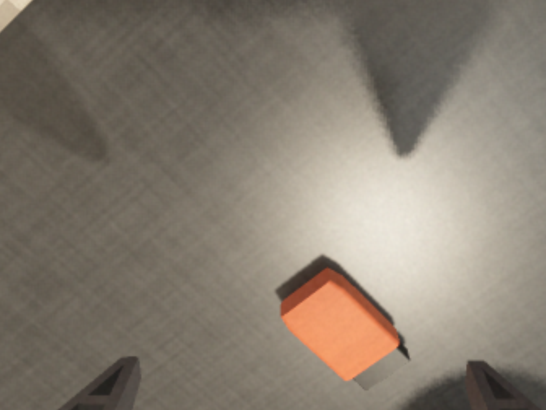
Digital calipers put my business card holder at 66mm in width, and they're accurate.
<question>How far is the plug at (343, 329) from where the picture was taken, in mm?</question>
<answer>221</answer>
